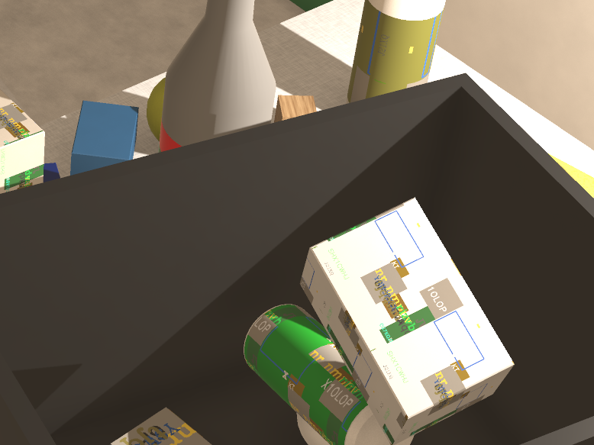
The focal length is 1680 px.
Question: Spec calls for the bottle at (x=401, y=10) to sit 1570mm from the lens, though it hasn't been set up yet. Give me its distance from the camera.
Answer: About 1350mm from the camera.

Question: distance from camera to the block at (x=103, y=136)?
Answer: Depth: 1329mm.

